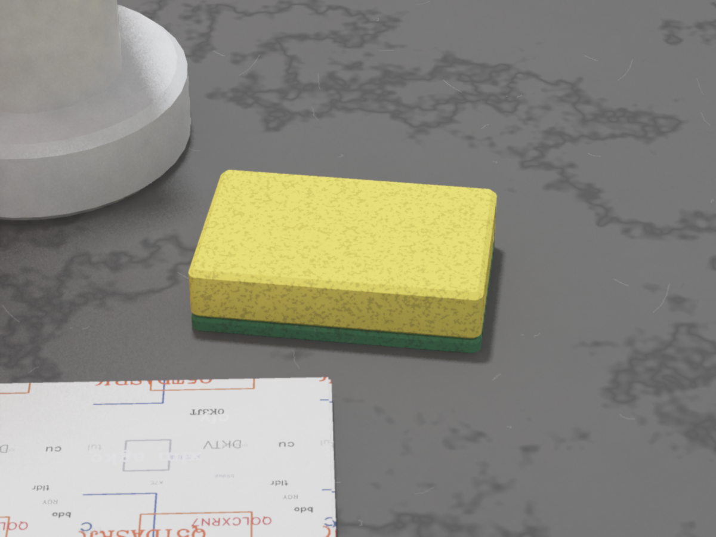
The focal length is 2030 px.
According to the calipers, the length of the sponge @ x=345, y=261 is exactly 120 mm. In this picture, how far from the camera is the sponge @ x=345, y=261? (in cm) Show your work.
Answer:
True span = 12.0 cm (as stated)
Opposite edges: (196, 247), (490, 272)
Apparent span = √((490 - 196)² + (272 - 247)²) = 295 px
Depth = focal length · true span / apparent span = 2030 · 12.0 / 295 = 82.6 cm
